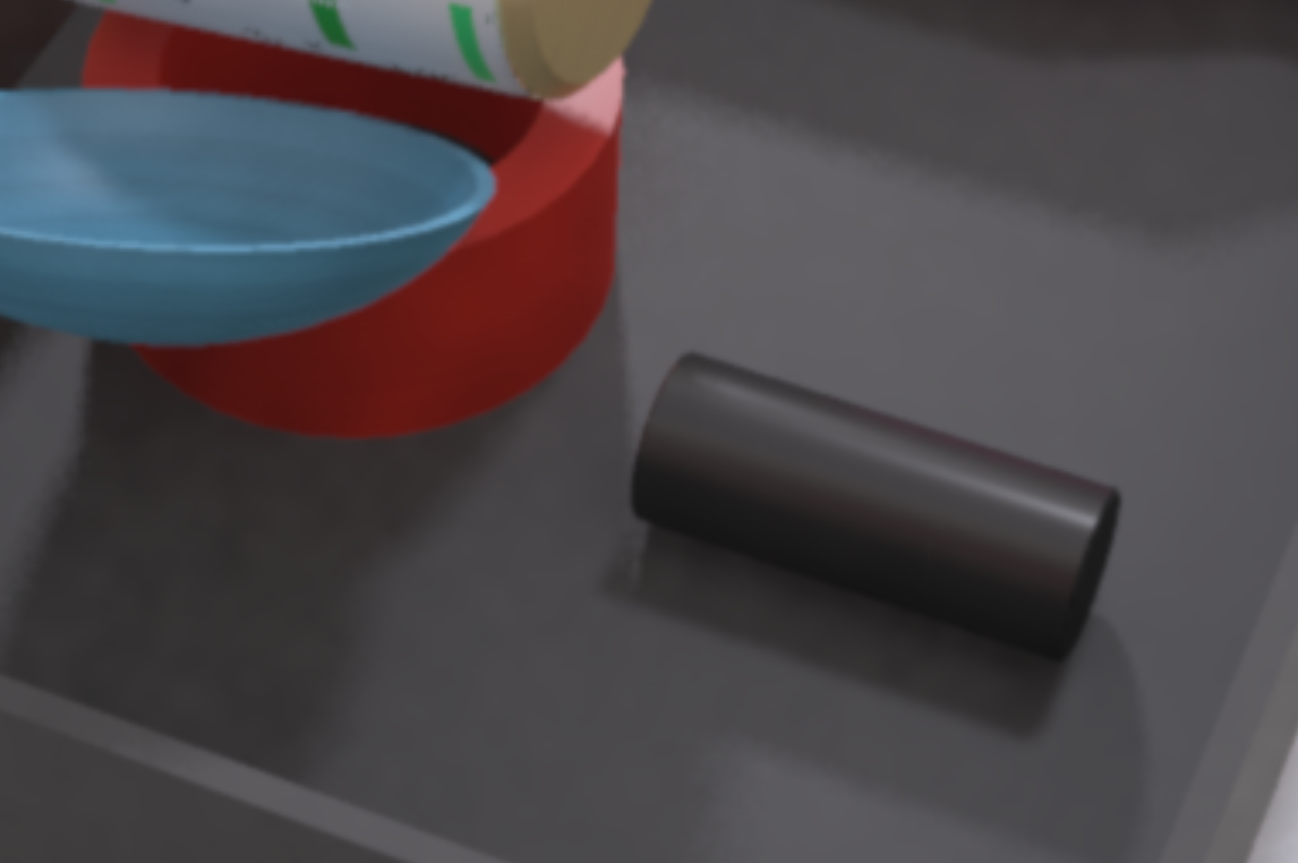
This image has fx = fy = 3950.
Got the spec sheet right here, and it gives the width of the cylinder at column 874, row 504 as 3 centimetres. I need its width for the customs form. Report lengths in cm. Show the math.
Actual span: about 3.0 cm, as given
So the width is 3.0 cm.
